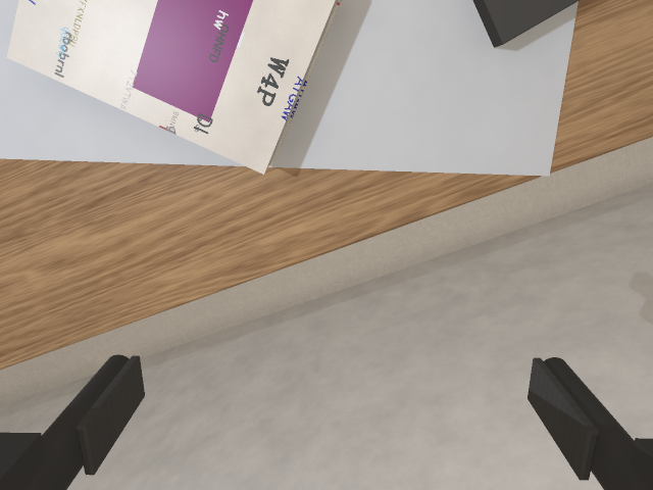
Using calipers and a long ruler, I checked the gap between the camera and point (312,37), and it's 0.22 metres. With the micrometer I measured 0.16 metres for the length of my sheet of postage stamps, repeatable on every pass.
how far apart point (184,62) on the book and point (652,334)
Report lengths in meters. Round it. It comes to 0.48 metres.
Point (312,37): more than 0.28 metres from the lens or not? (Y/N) N.
